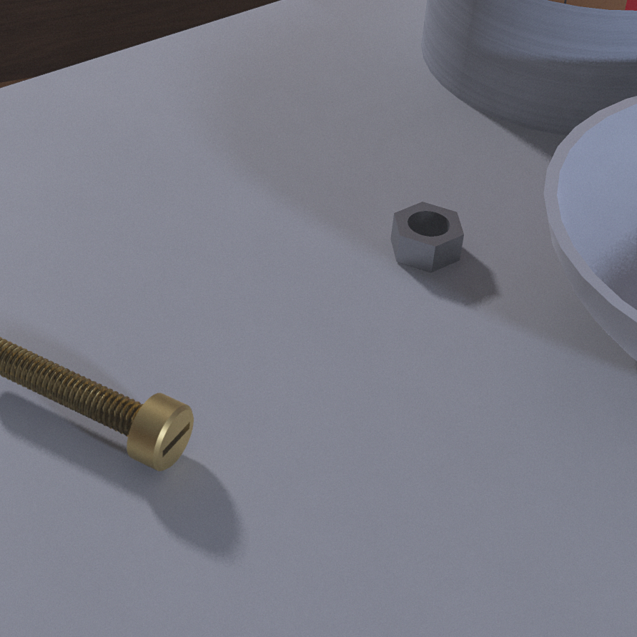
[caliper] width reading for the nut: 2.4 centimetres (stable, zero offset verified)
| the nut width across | 2.4 centimetres. |
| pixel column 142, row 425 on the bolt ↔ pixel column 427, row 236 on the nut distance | 13.5 centimetres. |
